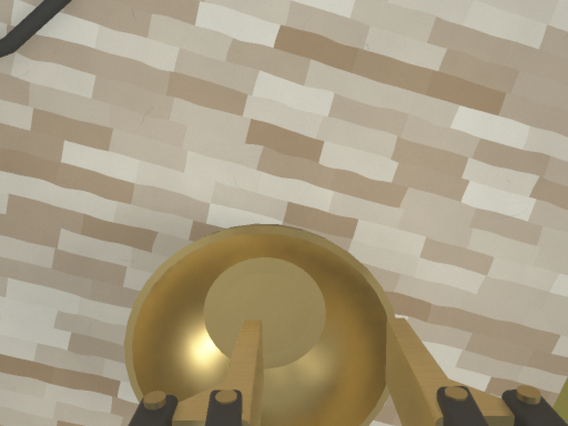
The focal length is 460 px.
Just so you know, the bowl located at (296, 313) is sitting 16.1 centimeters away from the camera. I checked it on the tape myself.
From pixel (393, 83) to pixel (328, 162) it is 3.2 centimeters.
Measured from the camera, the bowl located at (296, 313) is 16.1 centimeters away.
